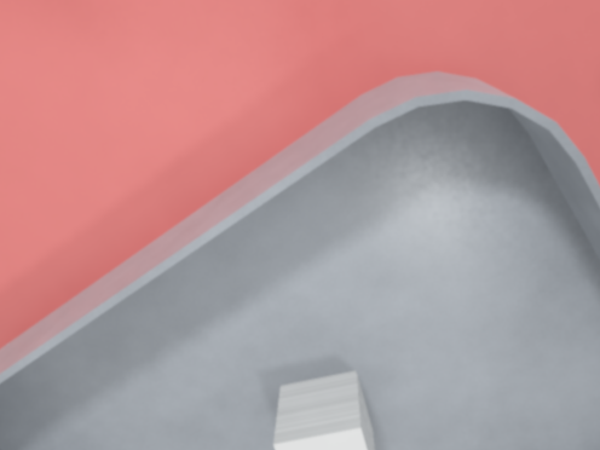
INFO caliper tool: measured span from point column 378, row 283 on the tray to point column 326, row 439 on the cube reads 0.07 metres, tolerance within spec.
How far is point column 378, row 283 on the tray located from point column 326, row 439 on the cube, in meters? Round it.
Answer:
0.07 metres
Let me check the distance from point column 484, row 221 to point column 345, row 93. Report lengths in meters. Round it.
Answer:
0.08 metres
